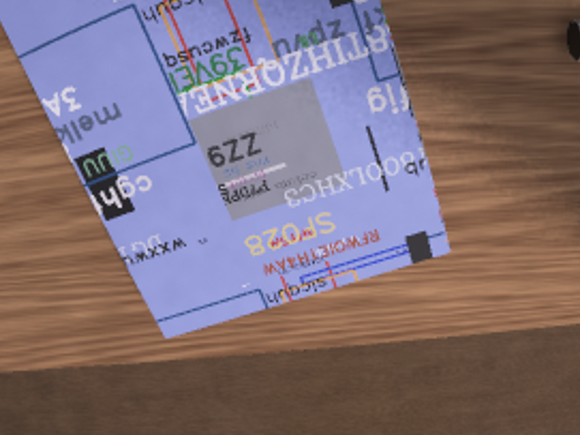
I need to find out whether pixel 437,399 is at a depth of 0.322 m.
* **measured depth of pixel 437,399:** 1.237 m
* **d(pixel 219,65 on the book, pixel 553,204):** 0.179 m
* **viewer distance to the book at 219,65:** 0.261 m
